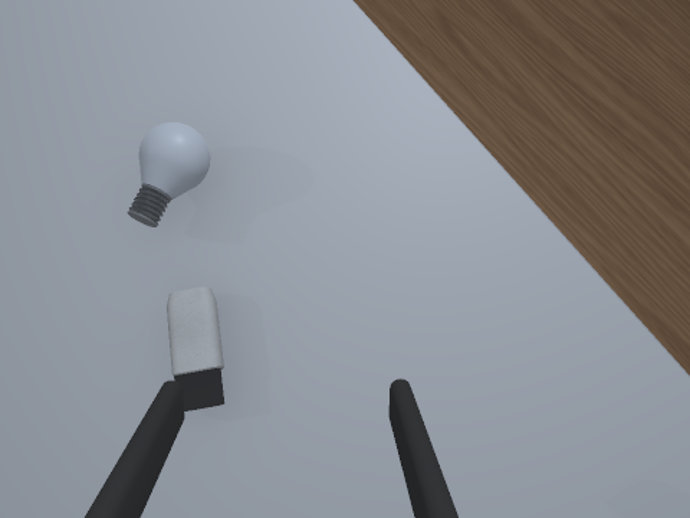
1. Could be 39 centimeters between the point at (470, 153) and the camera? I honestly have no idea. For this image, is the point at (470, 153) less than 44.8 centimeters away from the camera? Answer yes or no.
Yes.
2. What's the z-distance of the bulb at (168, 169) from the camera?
Approximately 24.2 centimeters.
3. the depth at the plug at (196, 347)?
Approximately 23.1 centimeters.
